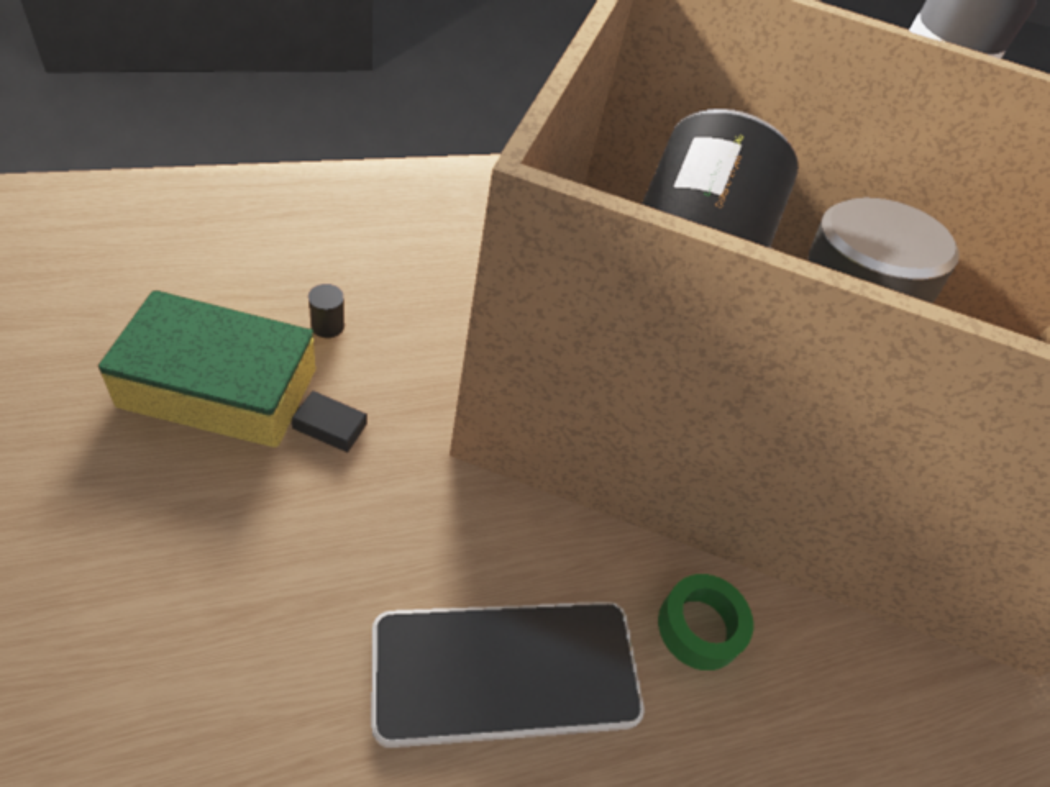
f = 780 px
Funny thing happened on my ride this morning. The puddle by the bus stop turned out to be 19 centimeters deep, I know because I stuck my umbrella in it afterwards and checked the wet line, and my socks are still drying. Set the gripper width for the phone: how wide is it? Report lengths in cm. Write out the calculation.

Distance from the camera ≈ 41.2 cm
Opposite edges: (499, 606), (509, 737)
Size in the image = √((509 - 499)² + (737 - 606)²) = 131 px
Actual size = distance from the camera × size in the image / focal length = 41.2 × 131 / 780 = 6.9 cm
